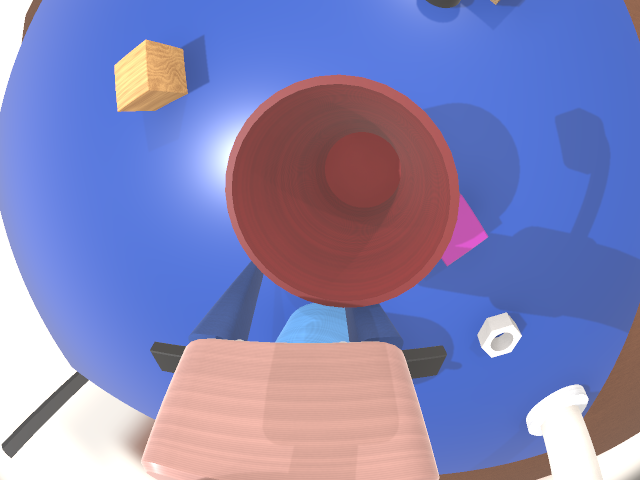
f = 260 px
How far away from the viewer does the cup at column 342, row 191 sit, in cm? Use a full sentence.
Relative to the camera, the cup at column 342, row 191 sits at a depth of 17.4 centimetres.

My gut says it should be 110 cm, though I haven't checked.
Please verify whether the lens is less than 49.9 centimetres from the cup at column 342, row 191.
yes

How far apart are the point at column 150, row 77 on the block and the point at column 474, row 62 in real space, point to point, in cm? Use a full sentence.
The straight-line distance between the point at column 150, row 77 on the block and the point at column 474, row 62 is 22.1 centimetres.

